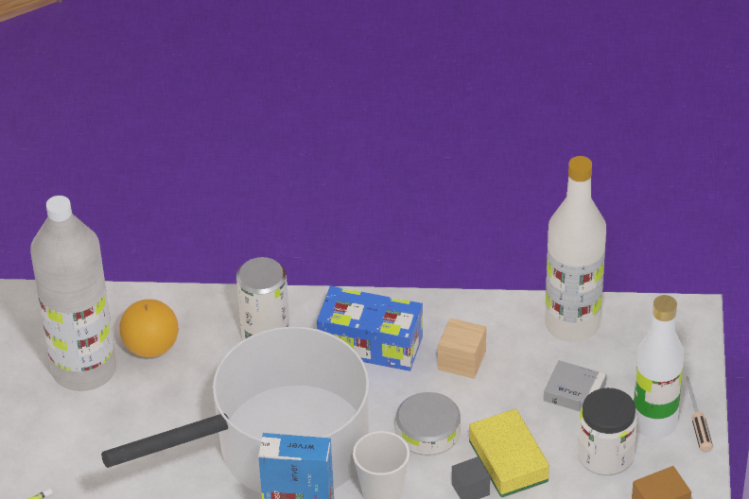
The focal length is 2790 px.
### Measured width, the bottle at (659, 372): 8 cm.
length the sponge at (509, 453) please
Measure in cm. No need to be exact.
15 cm

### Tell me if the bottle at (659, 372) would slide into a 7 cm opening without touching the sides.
No

